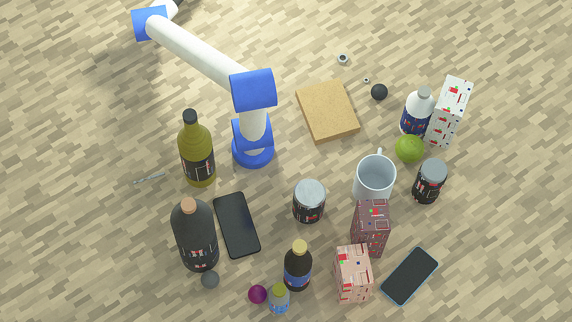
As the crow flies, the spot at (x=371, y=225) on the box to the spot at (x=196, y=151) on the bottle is 0.41 m.
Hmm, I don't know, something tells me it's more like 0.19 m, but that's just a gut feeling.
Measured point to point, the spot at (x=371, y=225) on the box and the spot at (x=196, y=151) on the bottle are 0.41 m apart.
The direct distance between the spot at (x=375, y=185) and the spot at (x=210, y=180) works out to 0.39 m.
